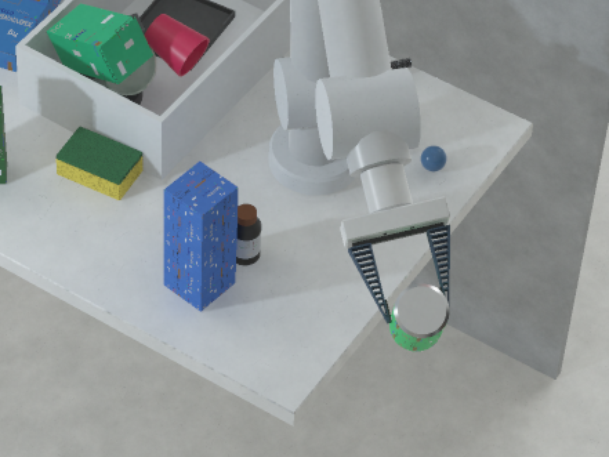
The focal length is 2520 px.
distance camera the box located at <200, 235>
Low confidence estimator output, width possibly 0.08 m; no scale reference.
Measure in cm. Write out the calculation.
Real span ≈ 9.7 cm
Edge pixels: (165, 236), (236, 236)
Span in the image = 236 - 165 = 71 px
Depth = focal length * real span / span in the image = 2520 * 9.7 / 71 = 344.3 cm
